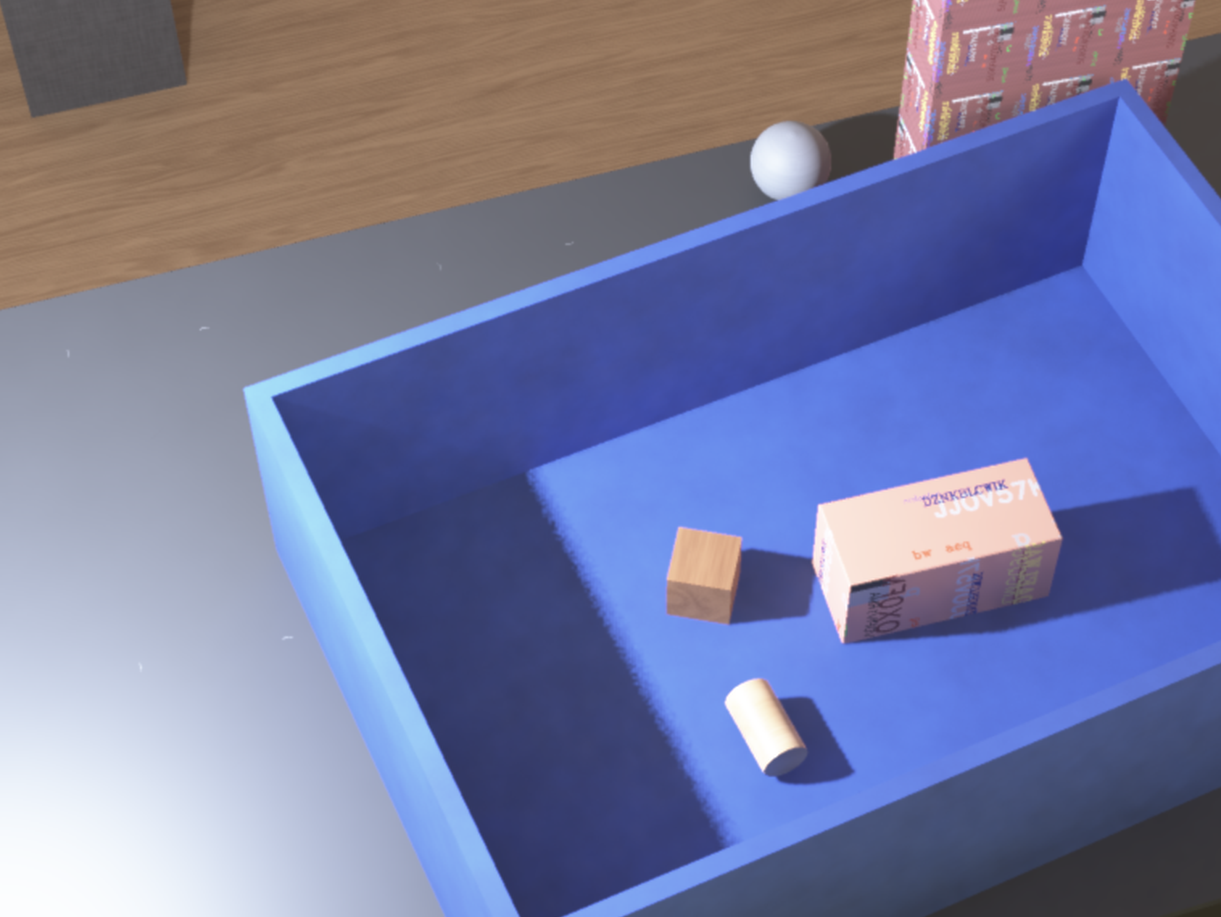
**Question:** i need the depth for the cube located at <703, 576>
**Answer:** 158 cm

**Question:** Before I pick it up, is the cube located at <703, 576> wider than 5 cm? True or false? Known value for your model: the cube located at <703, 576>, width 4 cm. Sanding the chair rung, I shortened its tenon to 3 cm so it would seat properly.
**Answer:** false

